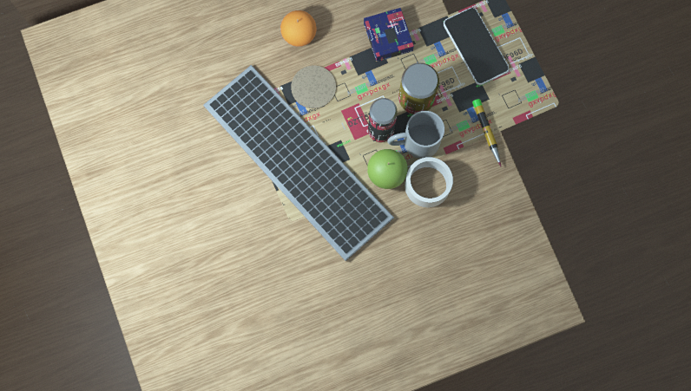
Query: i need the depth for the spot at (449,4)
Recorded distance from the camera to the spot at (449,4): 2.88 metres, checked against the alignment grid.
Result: 2.88 metres
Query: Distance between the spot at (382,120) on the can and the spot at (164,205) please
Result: 0.47 metres
